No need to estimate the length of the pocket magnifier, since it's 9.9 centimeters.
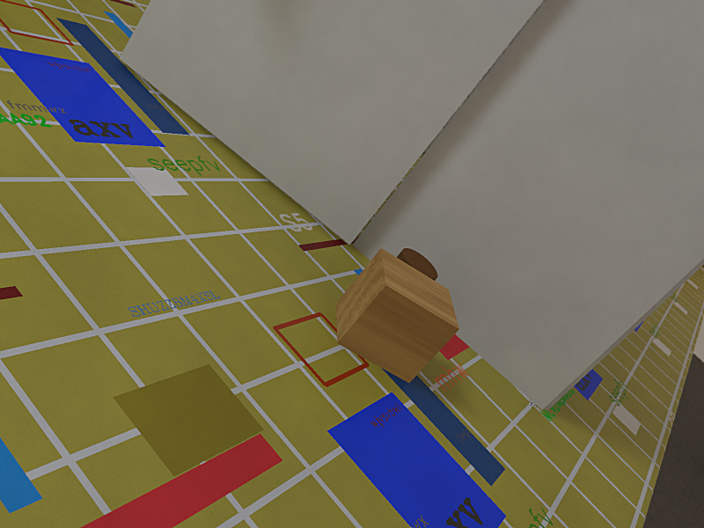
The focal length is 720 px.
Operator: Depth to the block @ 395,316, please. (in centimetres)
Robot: That's 35.2 centimeters.
